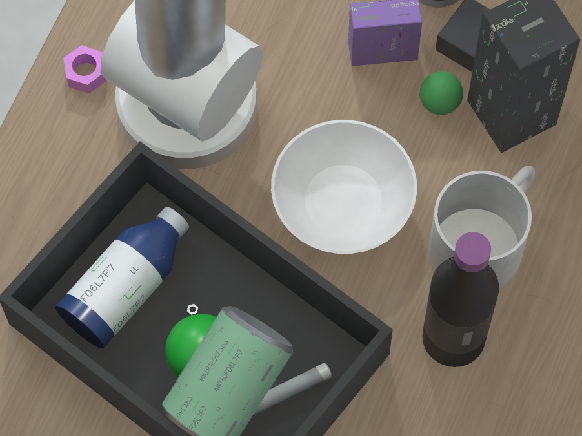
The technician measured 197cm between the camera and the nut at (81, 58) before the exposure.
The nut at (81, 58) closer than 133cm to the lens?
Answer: No.
